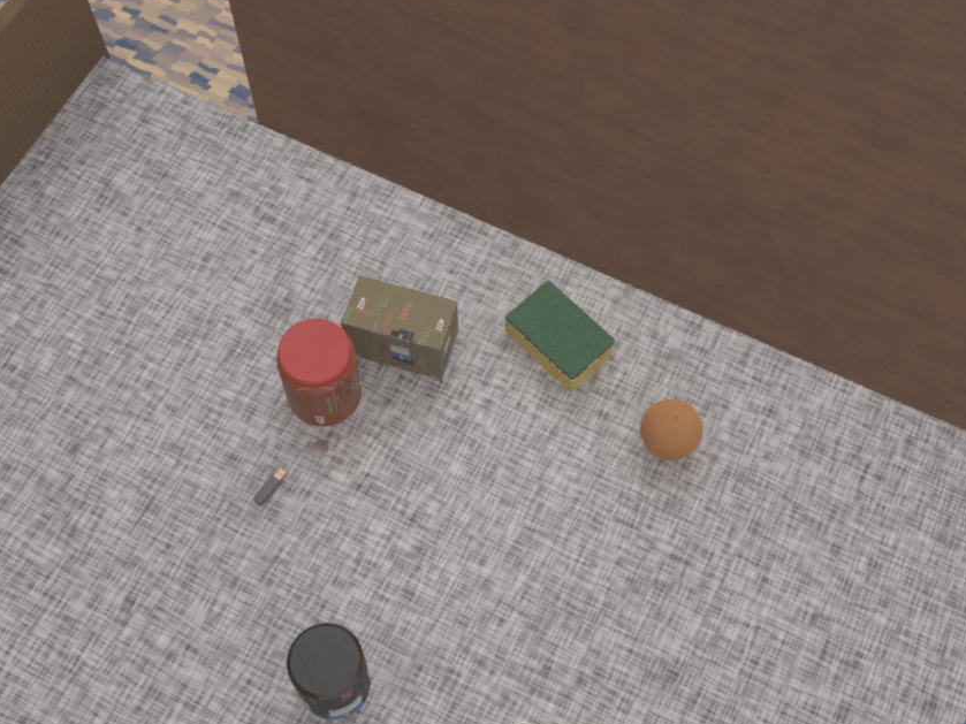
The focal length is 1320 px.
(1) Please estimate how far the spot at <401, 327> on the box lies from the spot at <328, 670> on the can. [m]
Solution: 0.39m
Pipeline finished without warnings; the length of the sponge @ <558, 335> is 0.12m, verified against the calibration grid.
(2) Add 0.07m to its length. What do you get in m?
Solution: 0.19m
